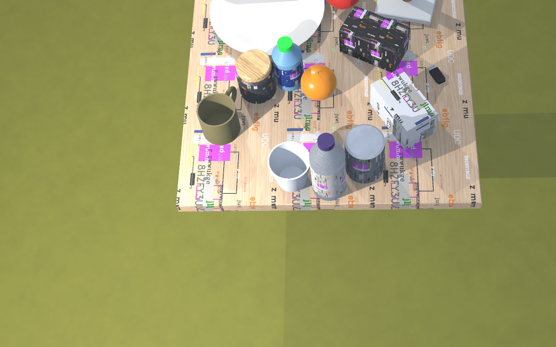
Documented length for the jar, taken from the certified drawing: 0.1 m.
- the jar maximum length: 0.1 m
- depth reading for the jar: 1.4 m
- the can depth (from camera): 1.3 m
